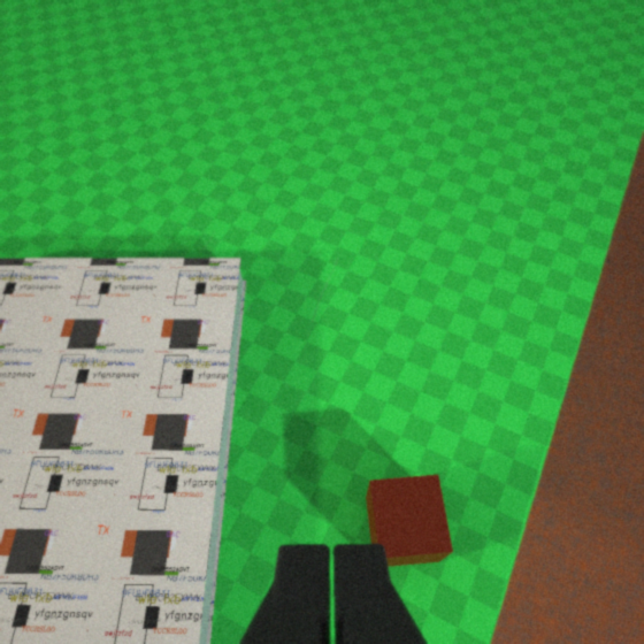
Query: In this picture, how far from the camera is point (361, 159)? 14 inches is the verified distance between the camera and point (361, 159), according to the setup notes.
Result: Measured from the camera, point (361, 159) is 14 inches away.
